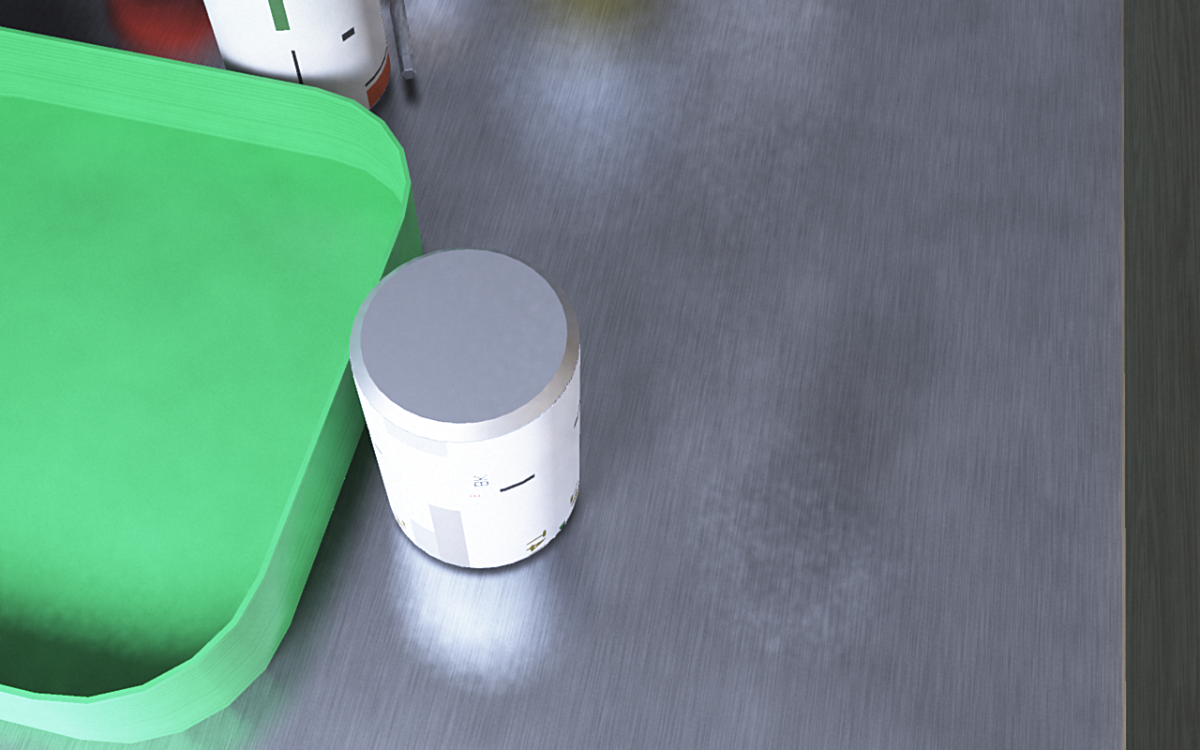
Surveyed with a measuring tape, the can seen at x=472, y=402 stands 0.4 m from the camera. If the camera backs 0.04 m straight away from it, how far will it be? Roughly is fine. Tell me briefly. That comes to 0.44 m.
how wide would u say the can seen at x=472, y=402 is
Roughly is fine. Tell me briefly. 0.07 m
